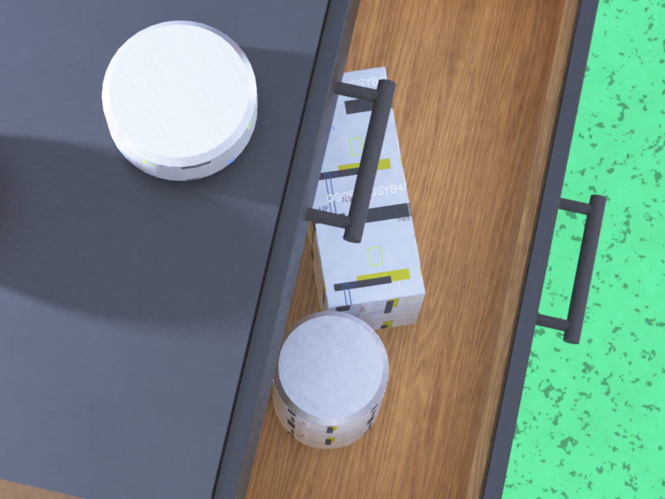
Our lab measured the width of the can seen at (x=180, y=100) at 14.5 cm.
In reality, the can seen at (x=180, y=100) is 14.5 cm wide.
